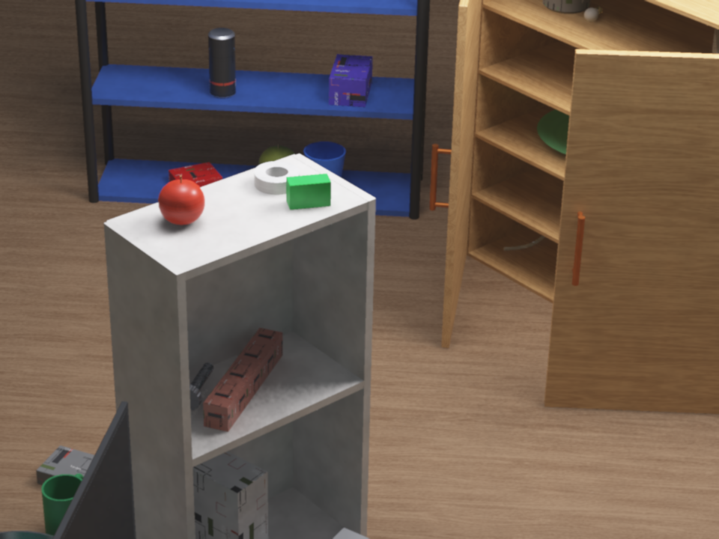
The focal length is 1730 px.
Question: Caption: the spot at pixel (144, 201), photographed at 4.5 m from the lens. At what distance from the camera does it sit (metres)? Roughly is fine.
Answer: 4.5 m

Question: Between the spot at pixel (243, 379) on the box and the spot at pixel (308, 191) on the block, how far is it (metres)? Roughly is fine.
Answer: 0.4 m

